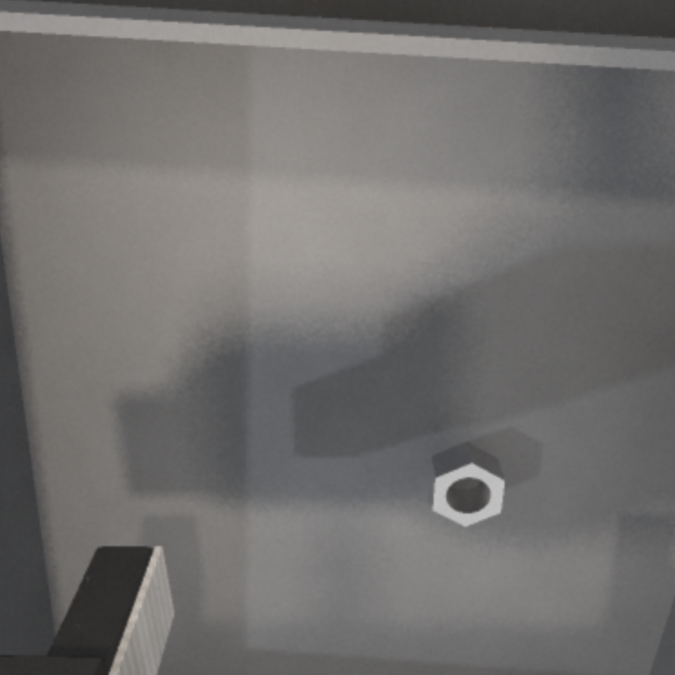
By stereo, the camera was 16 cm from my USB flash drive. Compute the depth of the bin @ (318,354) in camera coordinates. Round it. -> 16 cm.
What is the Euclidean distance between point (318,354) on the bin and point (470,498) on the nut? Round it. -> 5 cm.
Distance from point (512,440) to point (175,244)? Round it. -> 9 cm.
